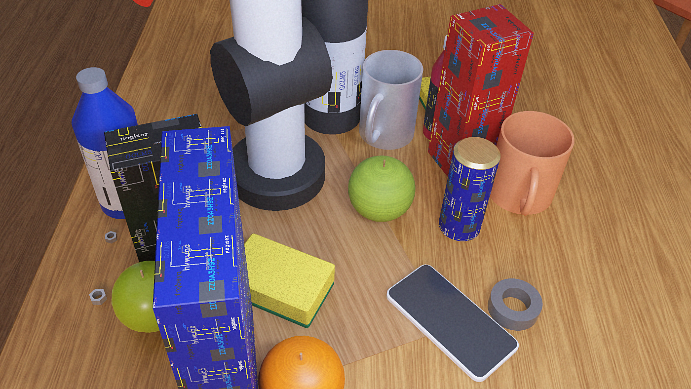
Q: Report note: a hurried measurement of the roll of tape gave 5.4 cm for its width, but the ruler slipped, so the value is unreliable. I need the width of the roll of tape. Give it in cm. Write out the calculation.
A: Distance from the camera ≈ 74.0 cm
Edge pixels: (490, 294), (539, 314)
Apparent size = √((539 - 490)² + (314 - 294)²) = 53 px
Focal length ≈ 660 px
Physical size = distance from the camera × apparent size / focal length = 74.0 × 53 / 660 = 5.9 cm
